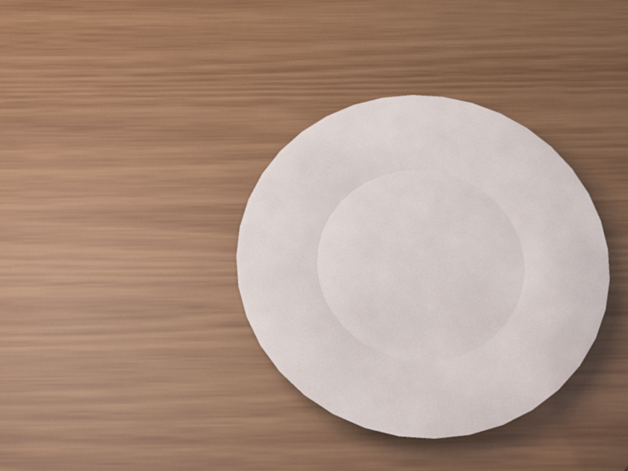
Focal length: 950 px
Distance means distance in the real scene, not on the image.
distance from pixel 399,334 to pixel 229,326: 9 centimeters
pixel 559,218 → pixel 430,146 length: 8.3 centimeters
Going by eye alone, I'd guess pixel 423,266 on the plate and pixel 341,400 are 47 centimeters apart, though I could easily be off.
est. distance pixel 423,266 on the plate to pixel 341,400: 8.9 centimeters
